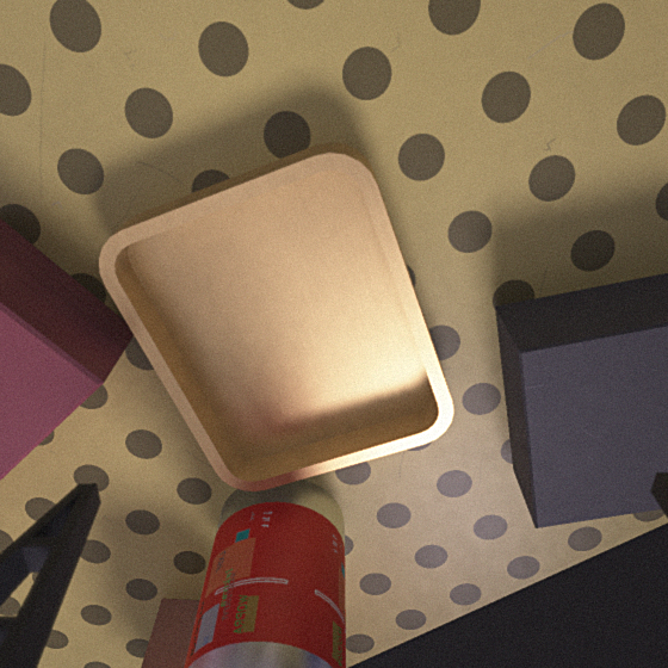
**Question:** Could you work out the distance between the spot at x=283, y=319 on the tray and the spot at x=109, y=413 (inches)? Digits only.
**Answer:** 3.2

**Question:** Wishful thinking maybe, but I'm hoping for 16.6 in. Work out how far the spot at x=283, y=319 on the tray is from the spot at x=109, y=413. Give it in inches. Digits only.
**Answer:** 3.2

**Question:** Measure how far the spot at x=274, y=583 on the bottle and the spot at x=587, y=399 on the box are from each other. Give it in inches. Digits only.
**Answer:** 4.6

